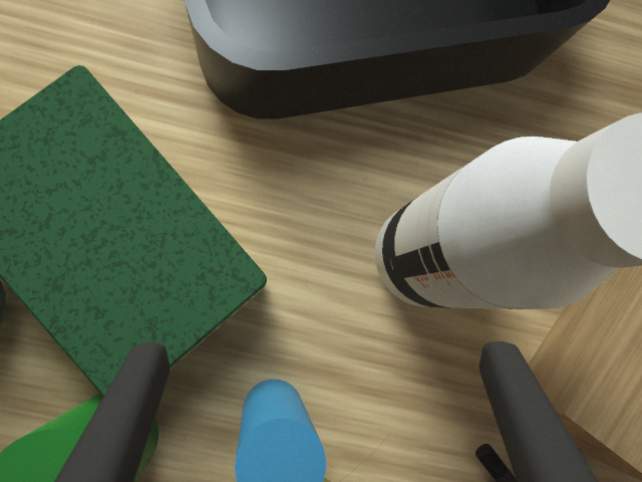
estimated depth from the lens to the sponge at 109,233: 192 millimetres.
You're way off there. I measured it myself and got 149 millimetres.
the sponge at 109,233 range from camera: 149 millimetres.
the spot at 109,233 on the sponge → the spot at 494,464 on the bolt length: 143 millimetres.
